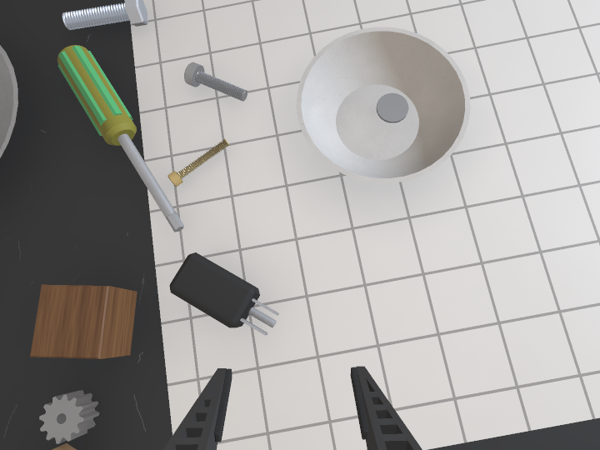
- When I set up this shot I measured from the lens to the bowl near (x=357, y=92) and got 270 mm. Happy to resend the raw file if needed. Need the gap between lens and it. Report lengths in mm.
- 270 mm
